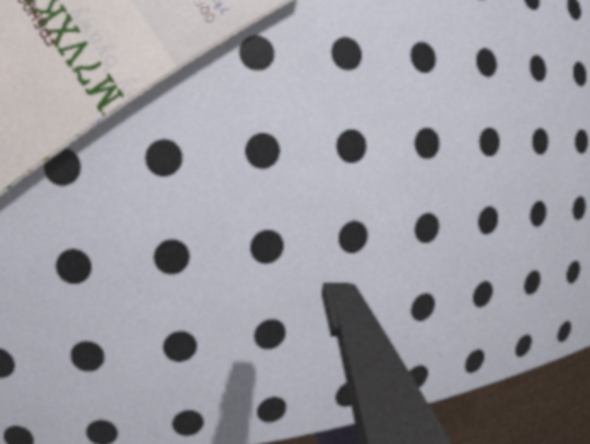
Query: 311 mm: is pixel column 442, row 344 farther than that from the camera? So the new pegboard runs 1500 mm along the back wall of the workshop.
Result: no
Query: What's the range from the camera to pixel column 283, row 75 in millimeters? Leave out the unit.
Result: 194
